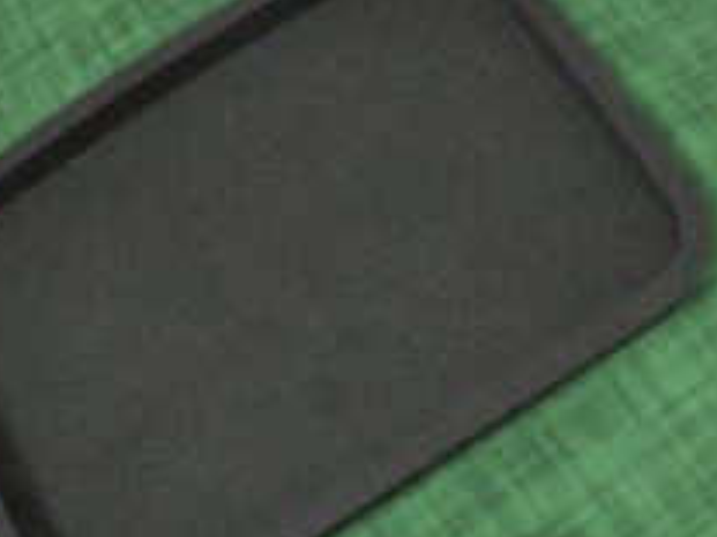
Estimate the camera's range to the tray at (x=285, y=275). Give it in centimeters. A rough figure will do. approximately 18 centimetres
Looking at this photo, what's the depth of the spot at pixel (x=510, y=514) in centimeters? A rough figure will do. approximately 16 centimetres
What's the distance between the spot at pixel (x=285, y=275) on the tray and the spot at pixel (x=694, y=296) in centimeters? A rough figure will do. approximately 8 centimetres
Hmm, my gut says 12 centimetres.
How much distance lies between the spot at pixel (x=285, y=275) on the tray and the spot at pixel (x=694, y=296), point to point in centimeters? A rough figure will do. approximately 8 centimetres
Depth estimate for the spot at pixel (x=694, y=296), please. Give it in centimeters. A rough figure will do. approximately 17 centimetres
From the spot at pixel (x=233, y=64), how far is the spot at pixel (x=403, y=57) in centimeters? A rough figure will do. approximately 4 centimetres
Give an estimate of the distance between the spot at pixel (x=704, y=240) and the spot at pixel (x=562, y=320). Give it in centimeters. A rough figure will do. approximately 3 centimetres
